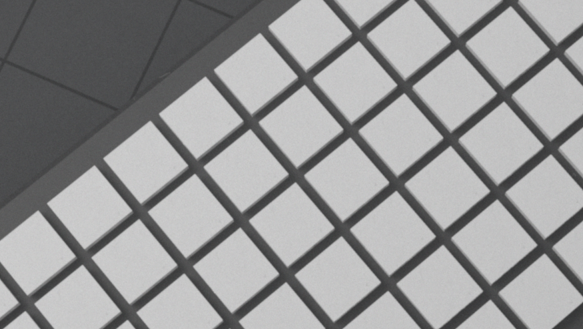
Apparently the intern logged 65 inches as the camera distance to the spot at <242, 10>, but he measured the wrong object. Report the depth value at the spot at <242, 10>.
18.9 inches from the camera.
